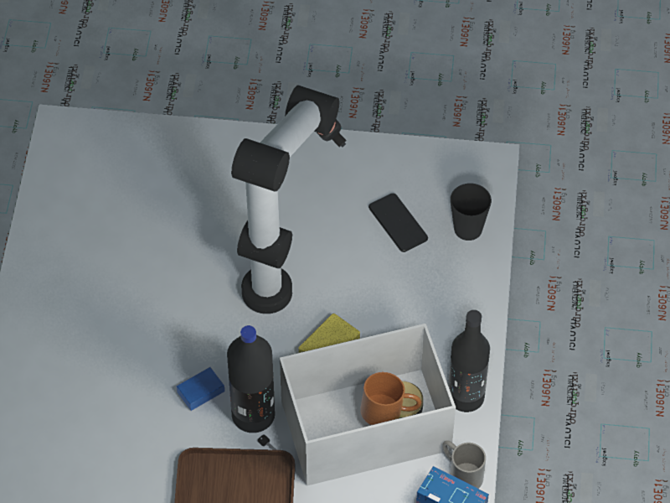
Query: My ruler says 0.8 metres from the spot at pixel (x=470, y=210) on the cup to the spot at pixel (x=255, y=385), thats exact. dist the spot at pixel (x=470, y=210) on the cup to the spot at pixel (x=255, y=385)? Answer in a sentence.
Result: The direct distance between the spot at pixel (x=470, y=210) on the cup and the spot at pixel (x=255, y=385) works out to 0.8 metres.
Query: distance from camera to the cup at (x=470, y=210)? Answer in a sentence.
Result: Along the camera's viewing axis, the cup at (x=470, y=210) is 5.2 metres out.
